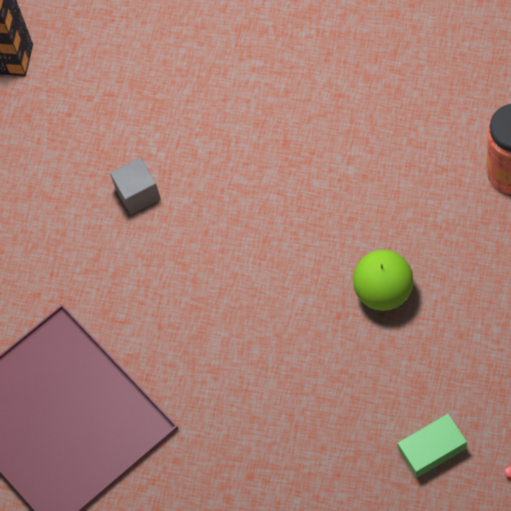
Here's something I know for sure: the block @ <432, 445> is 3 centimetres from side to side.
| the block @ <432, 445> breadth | 3 centimetres |
